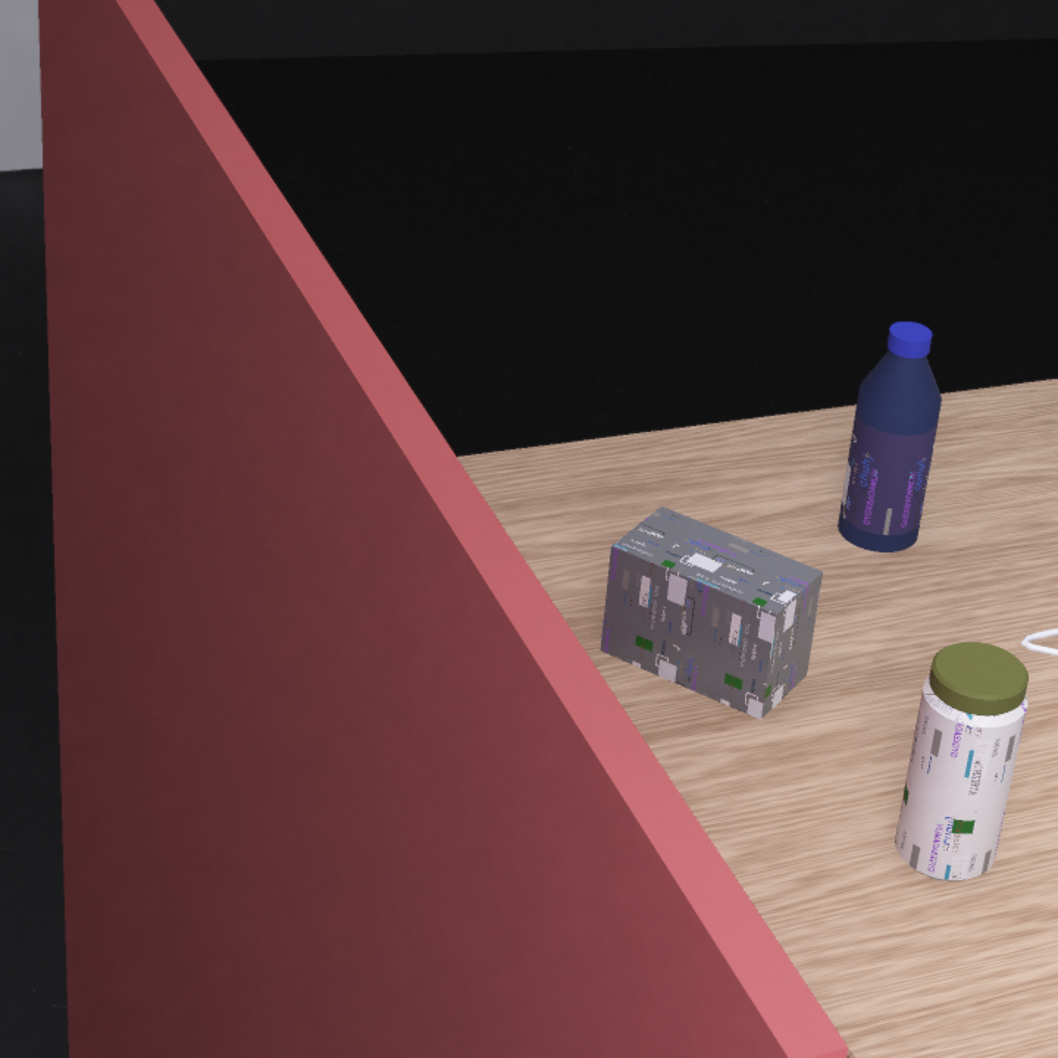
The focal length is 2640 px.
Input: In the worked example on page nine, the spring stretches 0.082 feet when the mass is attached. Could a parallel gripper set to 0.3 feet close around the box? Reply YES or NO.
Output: NO
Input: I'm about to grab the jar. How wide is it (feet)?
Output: 0.2
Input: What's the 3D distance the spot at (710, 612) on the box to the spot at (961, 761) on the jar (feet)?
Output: 0.8
